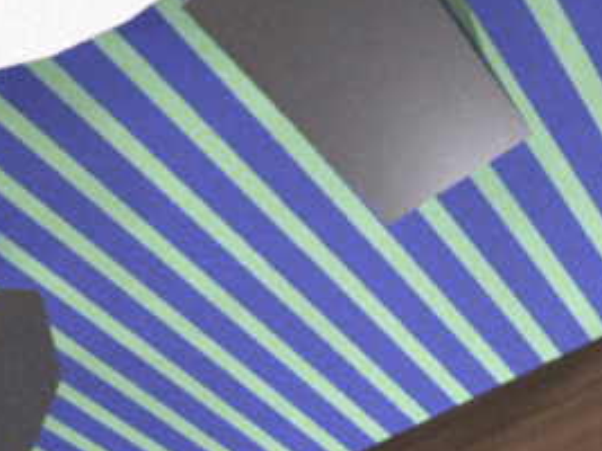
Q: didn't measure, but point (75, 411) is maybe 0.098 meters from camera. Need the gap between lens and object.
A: The range from the camera to point (75, 411) is 0.298 meters.
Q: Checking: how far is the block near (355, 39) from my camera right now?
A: The block near (355, 39) has a depth from the camera of 0.143 meters.
